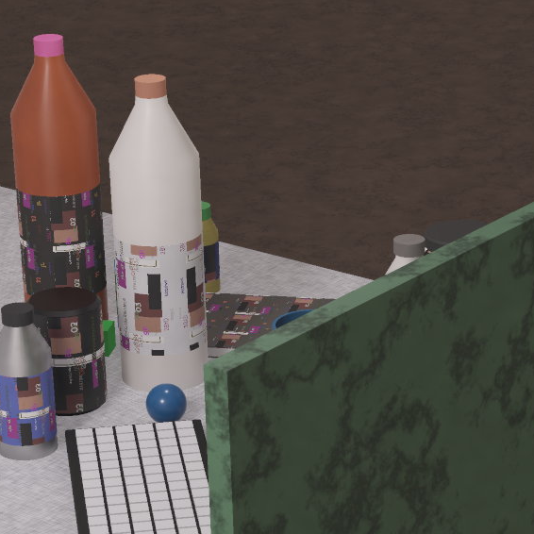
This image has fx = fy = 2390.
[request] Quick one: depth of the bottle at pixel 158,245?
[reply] Roughly 2.33 m.
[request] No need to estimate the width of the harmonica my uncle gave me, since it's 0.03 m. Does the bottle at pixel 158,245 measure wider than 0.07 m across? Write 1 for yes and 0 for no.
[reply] 1
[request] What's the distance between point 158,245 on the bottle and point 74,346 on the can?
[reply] Roughly 0.13 m.
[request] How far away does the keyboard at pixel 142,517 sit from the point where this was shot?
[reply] Roughly 2.1 m.
